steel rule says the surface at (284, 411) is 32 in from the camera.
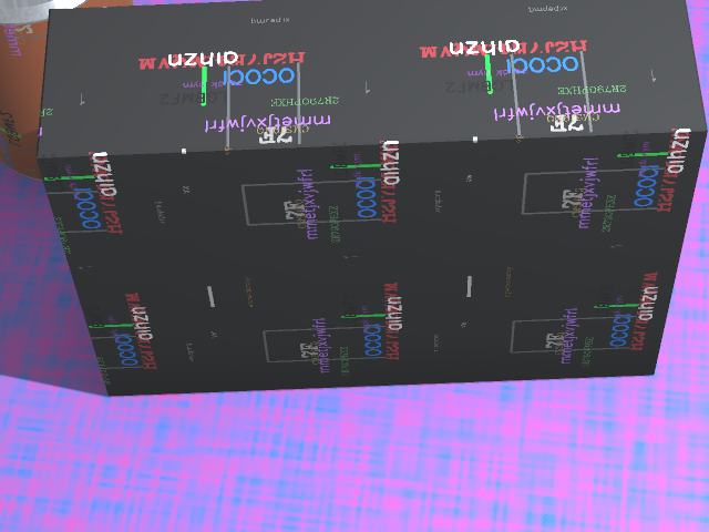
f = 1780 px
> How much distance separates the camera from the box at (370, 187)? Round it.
27 in
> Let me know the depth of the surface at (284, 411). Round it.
32 in
